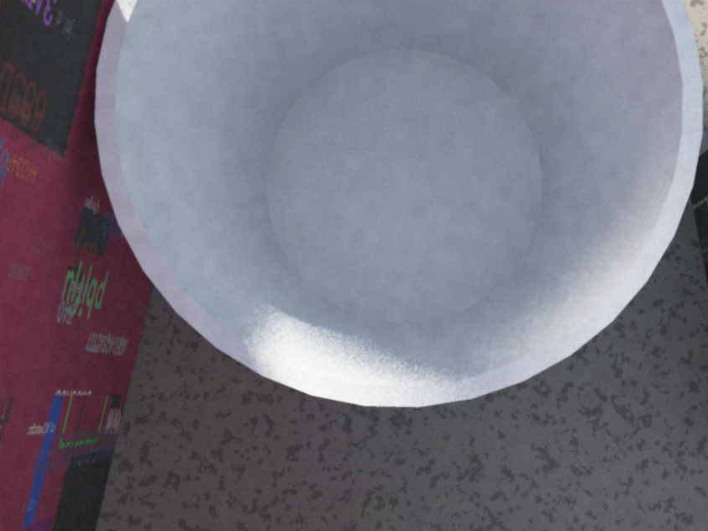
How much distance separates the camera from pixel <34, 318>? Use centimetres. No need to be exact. Looks like 20cm.
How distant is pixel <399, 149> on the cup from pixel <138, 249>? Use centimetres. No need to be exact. Roughly 9cm.
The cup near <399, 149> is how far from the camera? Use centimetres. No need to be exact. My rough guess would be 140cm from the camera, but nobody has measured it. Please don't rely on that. The cup near <399, 149> sits about 28cm away.
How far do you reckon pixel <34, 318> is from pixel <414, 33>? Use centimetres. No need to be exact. The distance is about 11cm.
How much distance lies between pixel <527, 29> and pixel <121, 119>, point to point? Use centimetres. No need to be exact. The distance is about 8cm.
